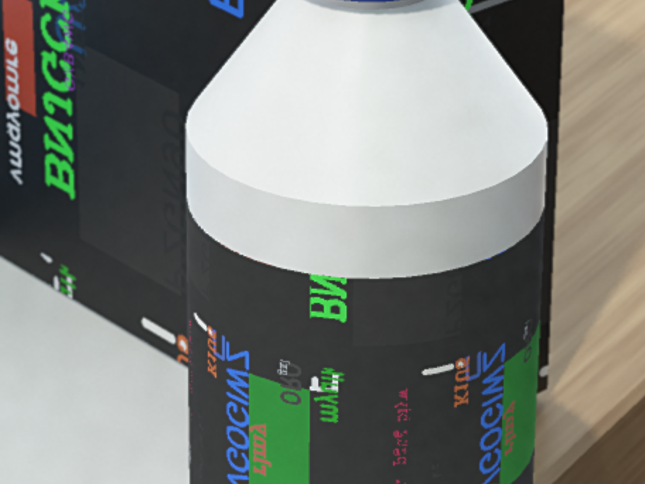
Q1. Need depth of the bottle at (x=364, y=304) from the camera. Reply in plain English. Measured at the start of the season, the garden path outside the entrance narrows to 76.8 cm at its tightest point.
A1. Around 62.4 cm.

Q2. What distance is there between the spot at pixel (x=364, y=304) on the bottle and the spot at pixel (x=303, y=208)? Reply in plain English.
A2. It's about 2.1 cm.

